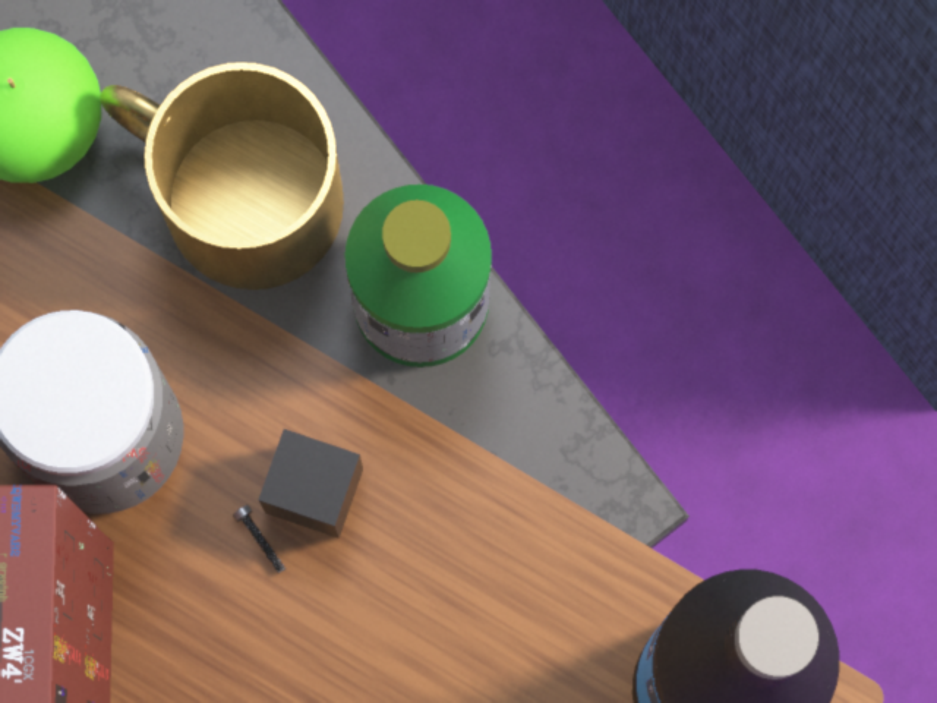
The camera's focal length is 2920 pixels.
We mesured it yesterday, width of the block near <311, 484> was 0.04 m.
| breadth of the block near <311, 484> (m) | 0.04 |
